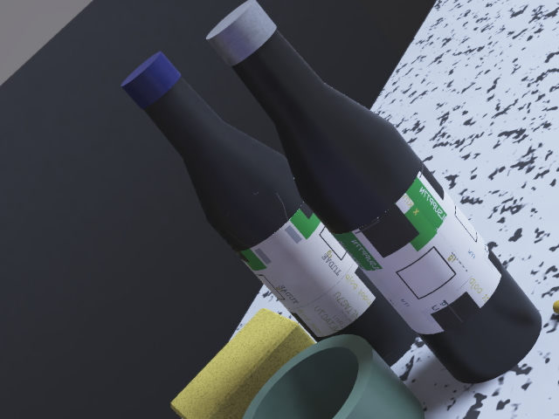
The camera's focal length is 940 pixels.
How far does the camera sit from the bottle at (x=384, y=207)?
0.459 metres.

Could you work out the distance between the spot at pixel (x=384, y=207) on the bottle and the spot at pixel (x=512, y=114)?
0.316 metres.

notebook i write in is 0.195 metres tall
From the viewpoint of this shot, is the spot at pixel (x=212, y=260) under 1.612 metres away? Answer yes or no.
Yes.

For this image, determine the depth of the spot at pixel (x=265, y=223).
0.536 metres.

